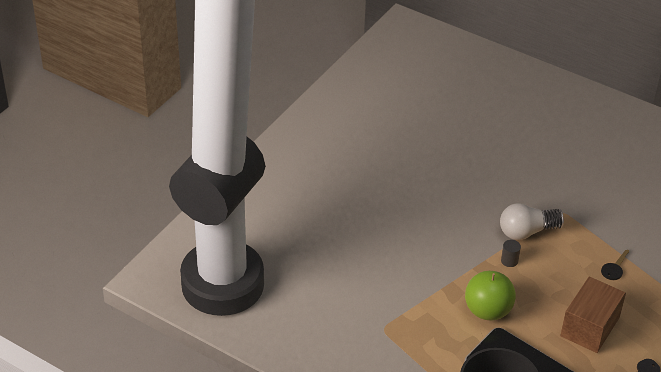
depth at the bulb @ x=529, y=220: 1.71 m
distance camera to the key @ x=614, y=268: 1.7 m
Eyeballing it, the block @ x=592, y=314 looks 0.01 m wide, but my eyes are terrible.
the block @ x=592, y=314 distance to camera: 1.59 m
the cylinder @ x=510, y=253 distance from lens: 1.69 m
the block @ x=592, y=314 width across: 0.06 m
